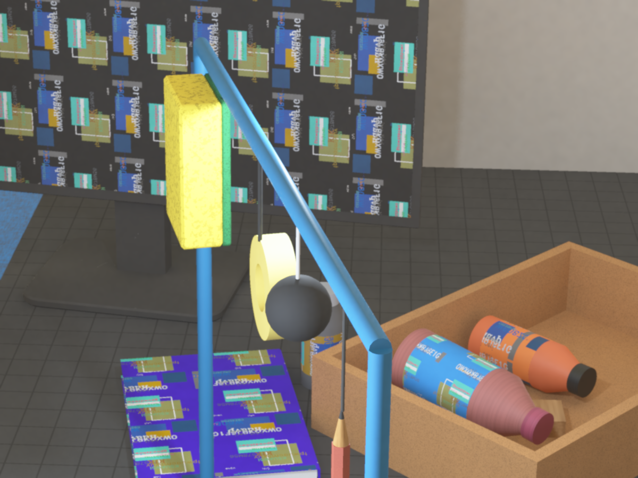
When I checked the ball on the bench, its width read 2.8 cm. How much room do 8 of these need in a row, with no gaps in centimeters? It works out to 22.4 cm.
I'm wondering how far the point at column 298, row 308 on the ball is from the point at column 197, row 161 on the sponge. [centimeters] I get 16.8 cm.
